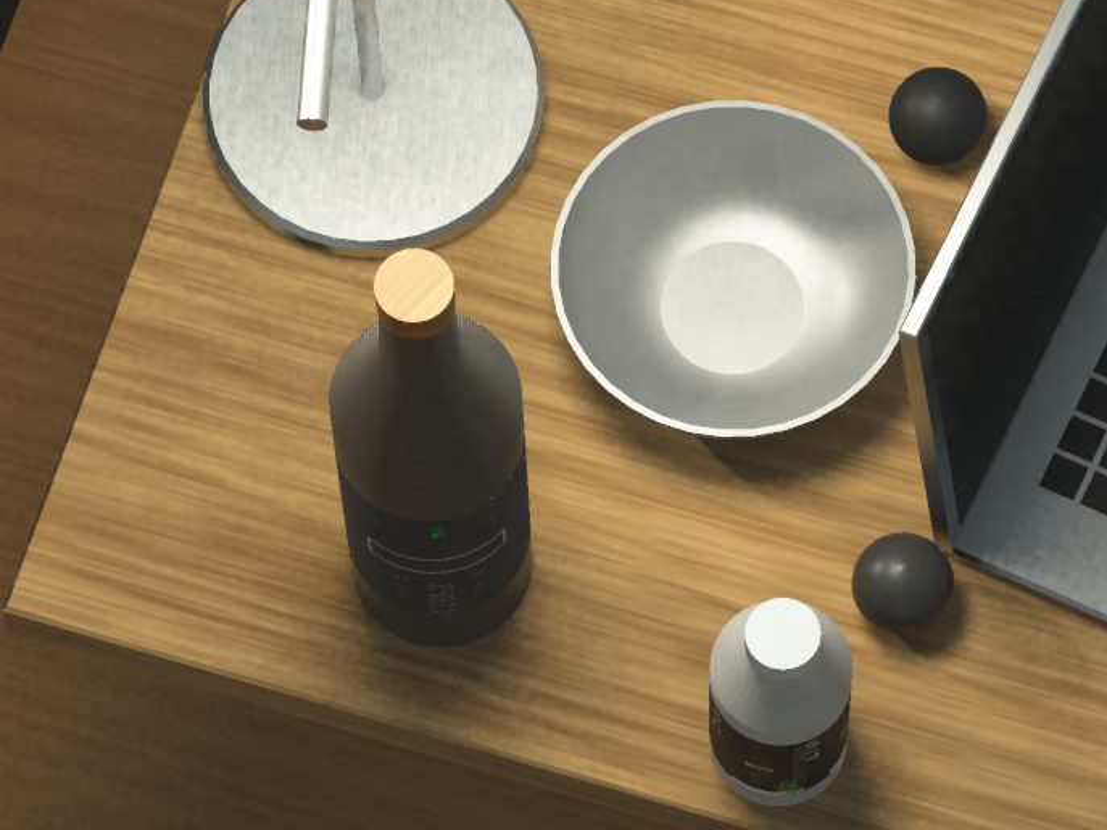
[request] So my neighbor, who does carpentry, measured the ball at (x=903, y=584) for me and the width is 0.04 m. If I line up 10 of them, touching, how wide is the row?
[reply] 0.4 m.
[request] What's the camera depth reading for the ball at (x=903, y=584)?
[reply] 2.43 m.
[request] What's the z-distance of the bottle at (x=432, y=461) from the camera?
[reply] 2.29 m.
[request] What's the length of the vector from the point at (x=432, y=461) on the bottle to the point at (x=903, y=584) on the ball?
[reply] 0.23 m.
